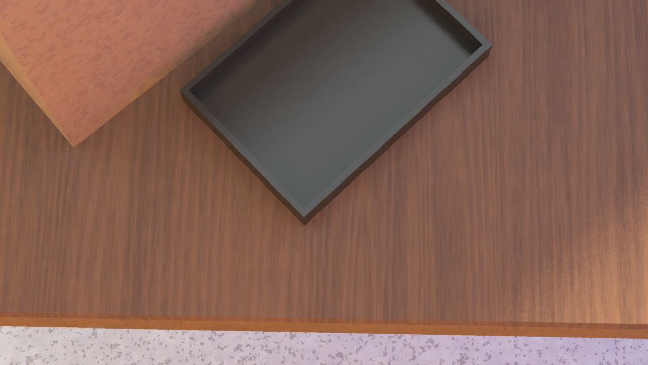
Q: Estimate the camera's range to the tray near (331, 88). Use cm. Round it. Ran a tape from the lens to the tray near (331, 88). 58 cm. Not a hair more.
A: 58
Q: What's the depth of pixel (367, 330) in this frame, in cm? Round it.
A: 57
